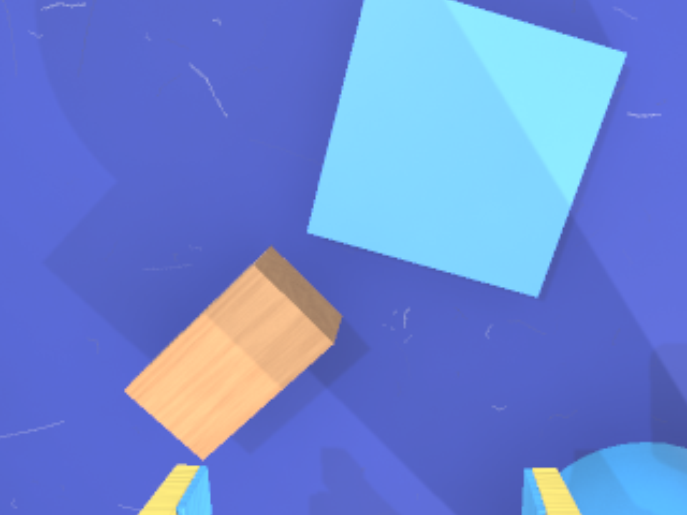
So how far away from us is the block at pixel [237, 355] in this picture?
roughly 7.6 inches
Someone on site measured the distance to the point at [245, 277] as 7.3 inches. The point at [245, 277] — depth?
7.3 inches
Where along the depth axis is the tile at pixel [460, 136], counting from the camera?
roughly 7.3 inches
